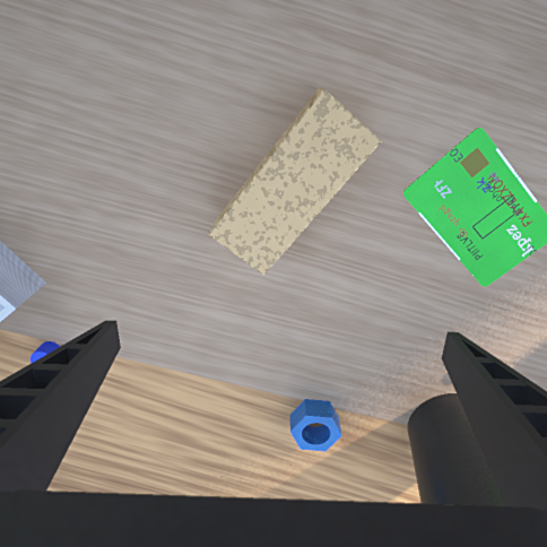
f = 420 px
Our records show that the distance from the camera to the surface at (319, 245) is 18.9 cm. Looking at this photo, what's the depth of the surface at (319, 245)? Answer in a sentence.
The camera is 18.9 cm from the surface at (319, 245).

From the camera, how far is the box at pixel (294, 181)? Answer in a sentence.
That's 15.5 cm.

